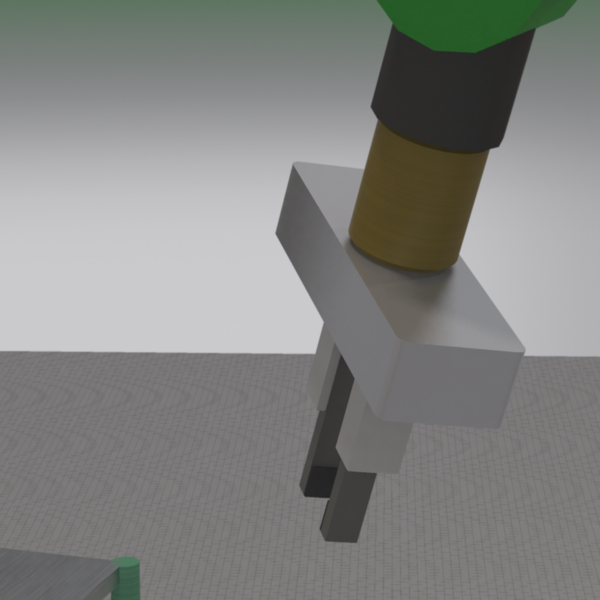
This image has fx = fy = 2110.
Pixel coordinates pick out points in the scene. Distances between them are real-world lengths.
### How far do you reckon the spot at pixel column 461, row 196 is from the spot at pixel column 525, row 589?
2971mm

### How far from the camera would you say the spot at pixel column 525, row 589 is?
3709mm

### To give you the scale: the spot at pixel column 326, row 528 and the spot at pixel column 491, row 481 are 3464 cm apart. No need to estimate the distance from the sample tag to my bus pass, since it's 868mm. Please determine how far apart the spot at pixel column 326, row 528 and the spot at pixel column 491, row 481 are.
About 3464mm, going by the photo. Is 3464 cm a typo?

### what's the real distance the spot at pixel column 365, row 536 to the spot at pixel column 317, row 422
3118mm

